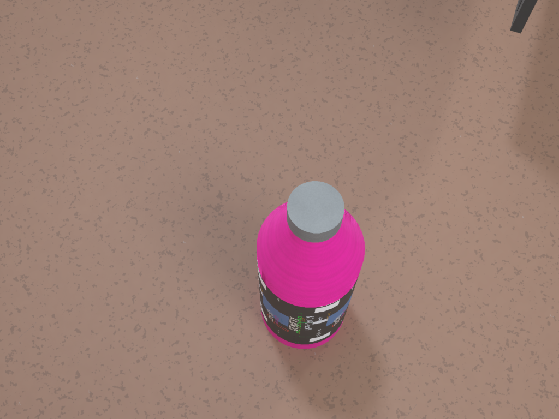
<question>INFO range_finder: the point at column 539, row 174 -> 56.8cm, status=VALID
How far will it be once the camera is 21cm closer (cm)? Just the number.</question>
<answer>35.8</answer>
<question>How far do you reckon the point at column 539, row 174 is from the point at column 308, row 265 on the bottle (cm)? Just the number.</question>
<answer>28.9</answer>
